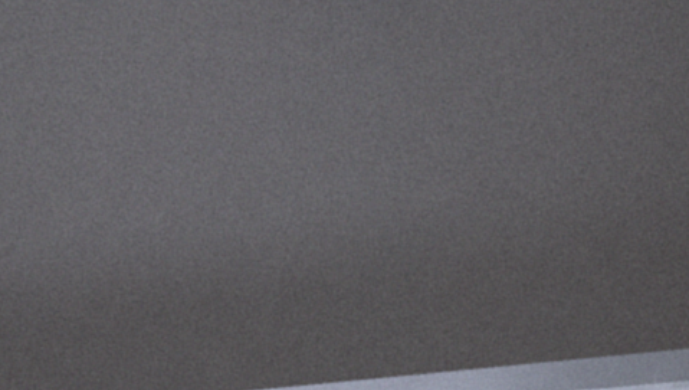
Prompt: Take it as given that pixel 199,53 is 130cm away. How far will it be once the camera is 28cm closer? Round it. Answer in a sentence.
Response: That would be 102cm.

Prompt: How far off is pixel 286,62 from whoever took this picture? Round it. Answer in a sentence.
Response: The camera is 133cm from pixel 286,62.

